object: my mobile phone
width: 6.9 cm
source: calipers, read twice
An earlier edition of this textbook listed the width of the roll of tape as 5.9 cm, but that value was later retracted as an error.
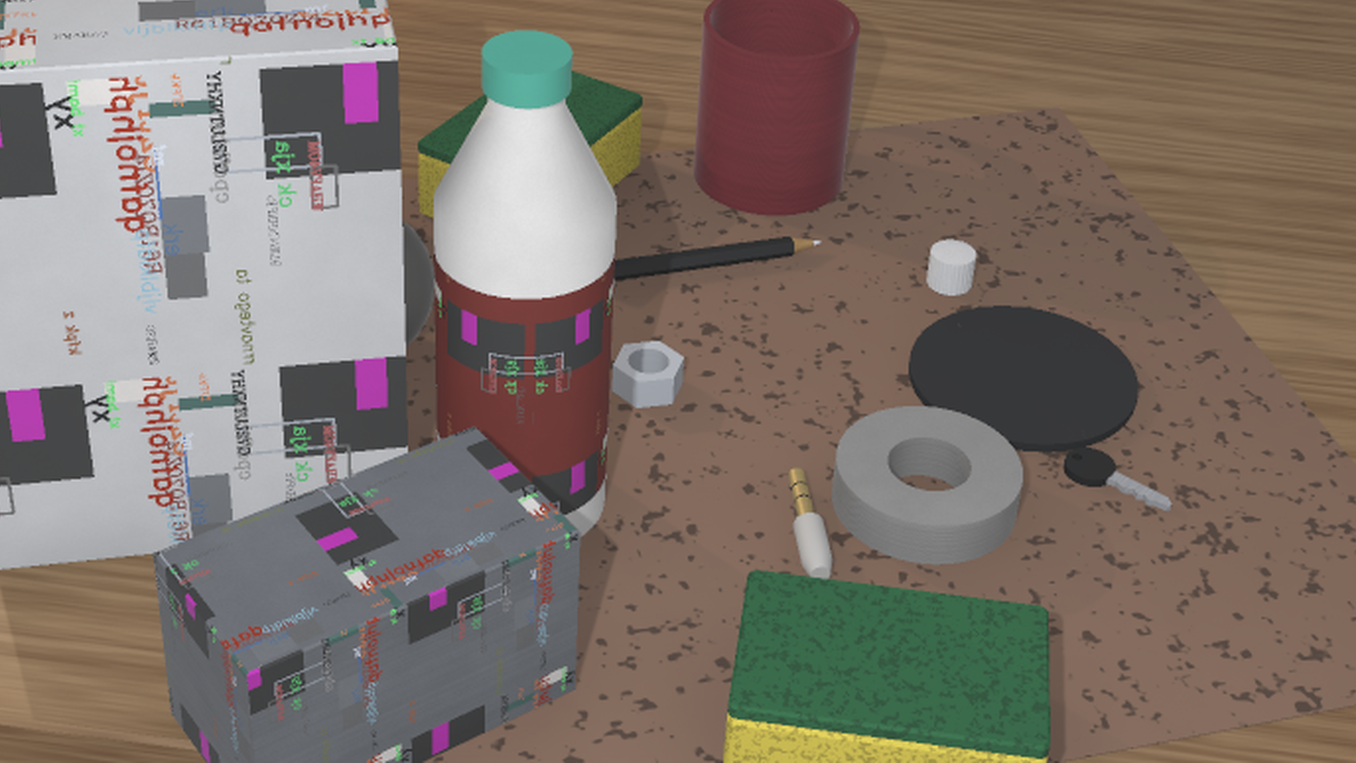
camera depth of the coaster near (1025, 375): 91.2 cm
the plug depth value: 81.7 cm
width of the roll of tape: 6.9 cm
